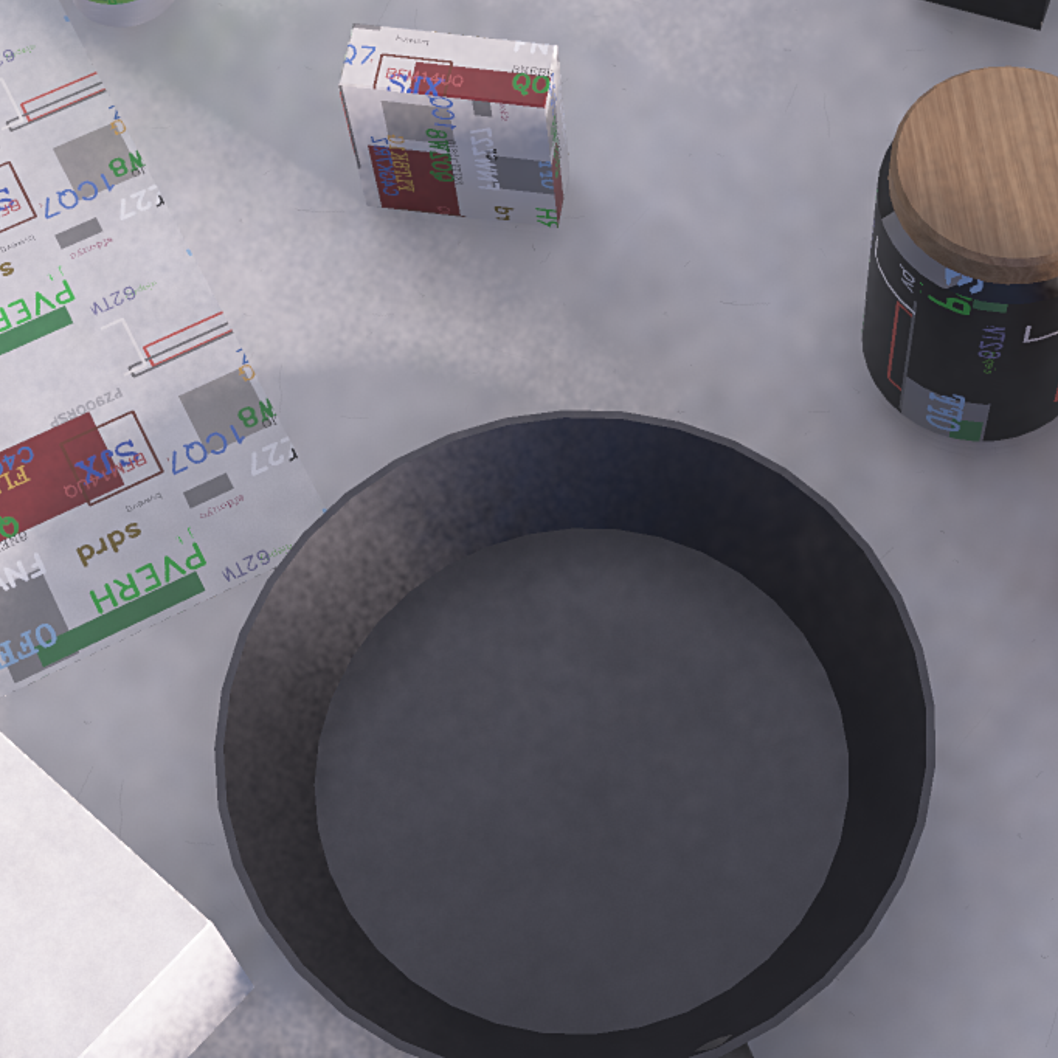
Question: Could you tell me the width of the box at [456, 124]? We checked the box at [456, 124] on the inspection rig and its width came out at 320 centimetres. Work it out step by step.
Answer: 320 centimetres can't be right, so I'll go by the picture.
Distance ~ 90.3 cm
Edge pixels: (344, 113), (565, 137)
Apparent size = sqrt((565 - 344)**2 + (137 - 113)**2) = 222 px
Focal length ~ 2430 px
Actual size = distance * apparent size / focal length = 90.3 * 222 / 2430 = 8.2 cm
